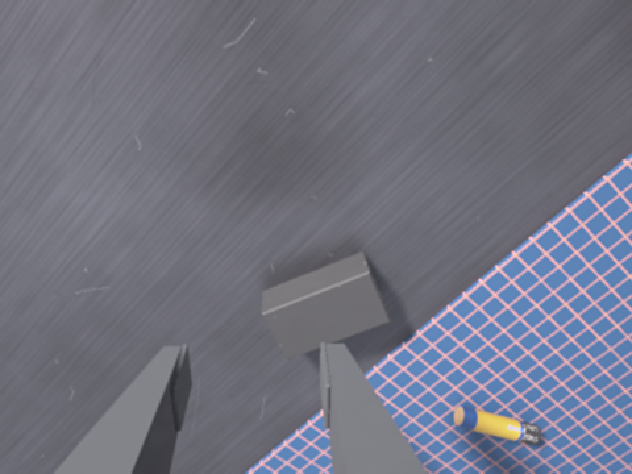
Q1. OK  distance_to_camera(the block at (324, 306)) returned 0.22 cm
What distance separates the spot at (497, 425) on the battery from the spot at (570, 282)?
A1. 0.082 meters

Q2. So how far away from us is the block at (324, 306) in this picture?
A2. Roughly 0.217 meters. The 0.22 cm figure must have the wrong number or unit.

